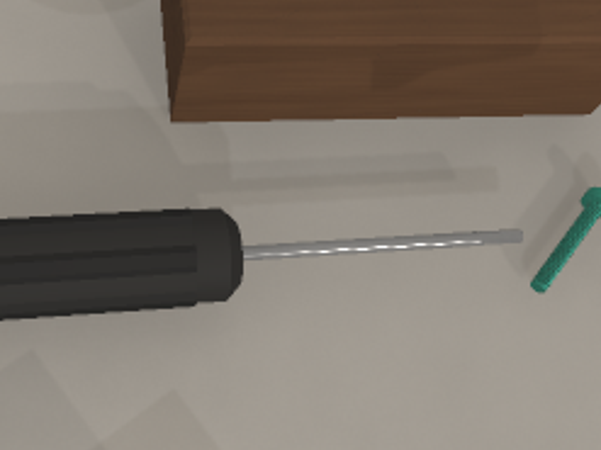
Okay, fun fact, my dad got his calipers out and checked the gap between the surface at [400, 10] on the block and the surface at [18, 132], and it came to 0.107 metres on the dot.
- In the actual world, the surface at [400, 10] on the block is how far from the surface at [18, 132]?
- 0.107 metres
